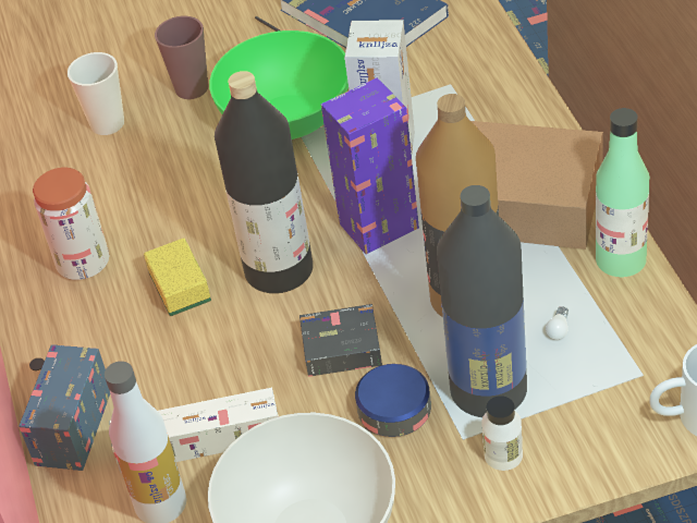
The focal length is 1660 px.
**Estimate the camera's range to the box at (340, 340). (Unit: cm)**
About 195 centimetres

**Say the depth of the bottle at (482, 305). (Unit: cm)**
About 173 centimetres

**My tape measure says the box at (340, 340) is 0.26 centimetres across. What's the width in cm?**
It looks closer to 9 centimetres, so I'd double-check that 0.26 centimetres.

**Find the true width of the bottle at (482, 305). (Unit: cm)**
About 9 centimetres

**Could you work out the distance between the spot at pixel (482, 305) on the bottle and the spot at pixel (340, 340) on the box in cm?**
About 26 centimetres

